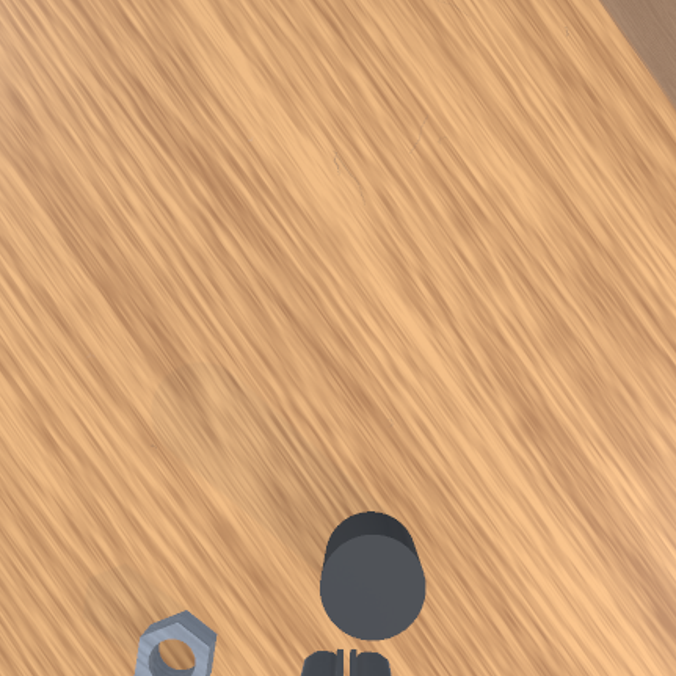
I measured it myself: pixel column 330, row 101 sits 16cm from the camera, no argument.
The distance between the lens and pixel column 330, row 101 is 16cm.
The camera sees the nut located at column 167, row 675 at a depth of 15cm.
